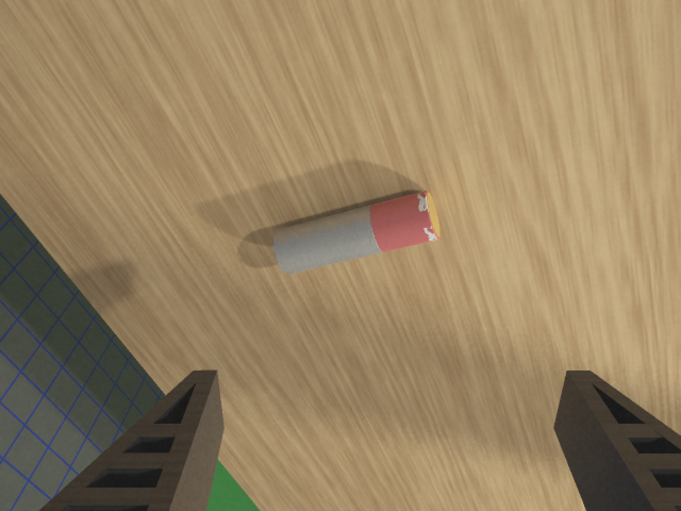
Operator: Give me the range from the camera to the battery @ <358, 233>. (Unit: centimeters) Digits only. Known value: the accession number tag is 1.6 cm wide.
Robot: 24
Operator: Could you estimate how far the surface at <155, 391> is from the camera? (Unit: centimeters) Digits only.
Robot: 88.8
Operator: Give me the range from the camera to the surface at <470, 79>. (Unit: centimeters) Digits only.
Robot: 21.4
